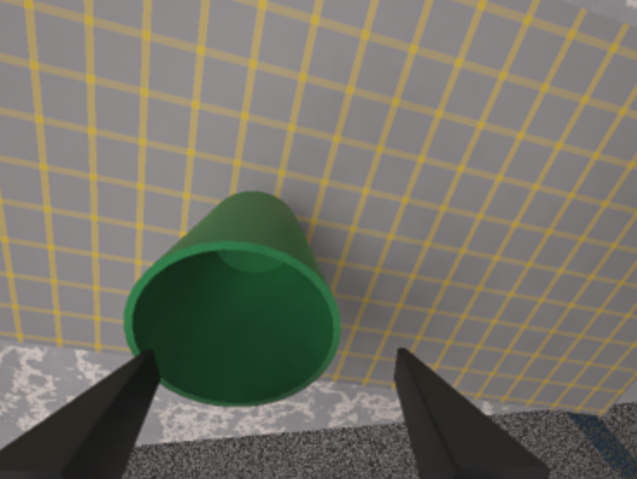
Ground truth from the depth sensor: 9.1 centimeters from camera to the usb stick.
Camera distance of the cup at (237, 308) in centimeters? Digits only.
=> 18
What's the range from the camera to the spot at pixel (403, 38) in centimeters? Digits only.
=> 15.8
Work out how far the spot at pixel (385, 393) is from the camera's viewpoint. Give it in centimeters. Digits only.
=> 27.8
